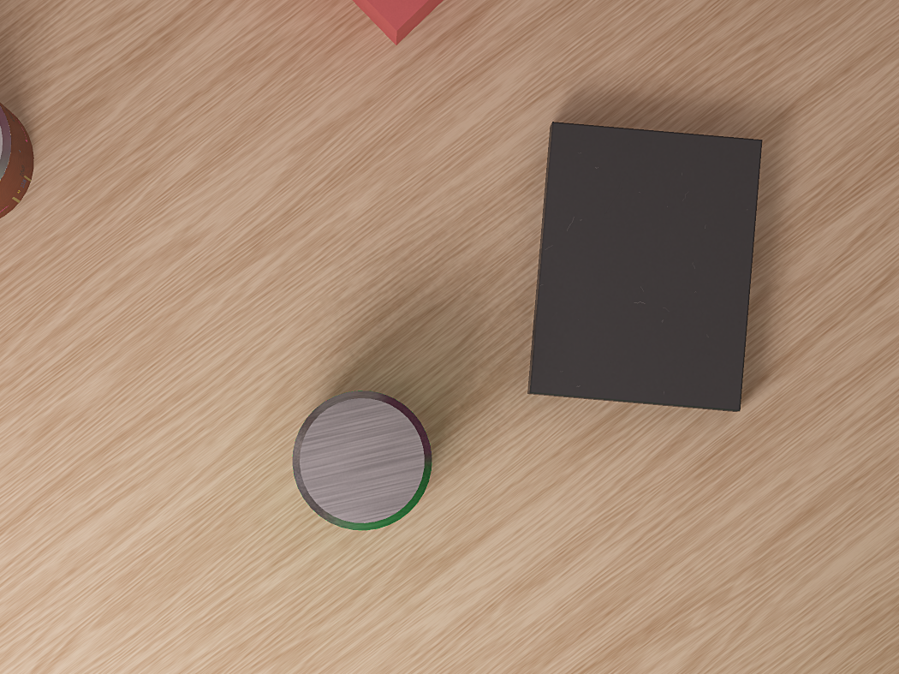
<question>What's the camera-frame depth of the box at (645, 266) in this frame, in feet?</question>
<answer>approximately 5.3 ft</answer>
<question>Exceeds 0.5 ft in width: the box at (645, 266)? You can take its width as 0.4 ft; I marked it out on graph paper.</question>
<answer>no</answer>
